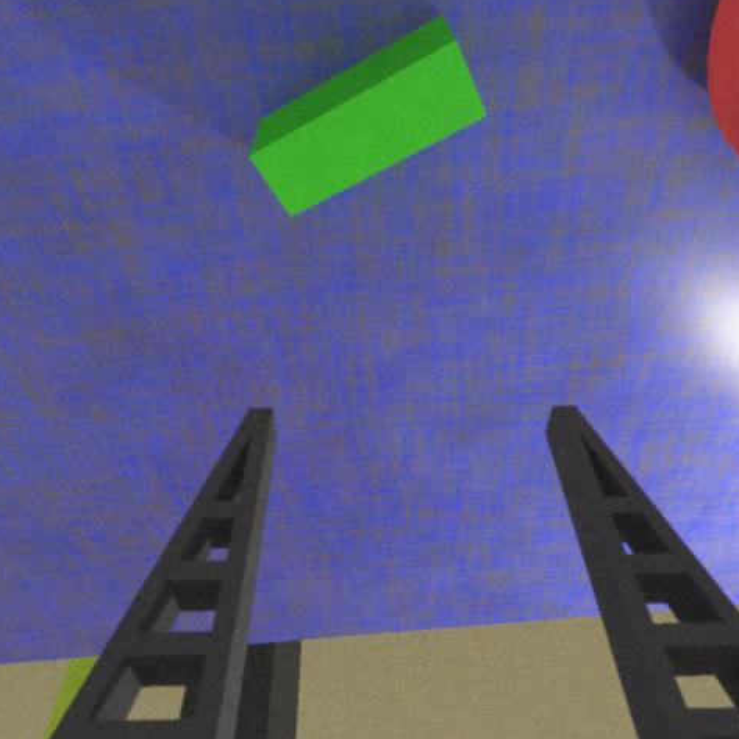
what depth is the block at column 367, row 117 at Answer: 0.23 m
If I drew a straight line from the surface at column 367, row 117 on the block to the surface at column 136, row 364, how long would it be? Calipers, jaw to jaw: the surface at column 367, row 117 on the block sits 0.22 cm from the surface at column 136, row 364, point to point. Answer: 0.22 cm can't be right. It looks like about 0.221 m.
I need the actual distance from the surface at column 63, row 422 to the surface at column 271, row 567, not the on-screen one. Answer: 0.224 m
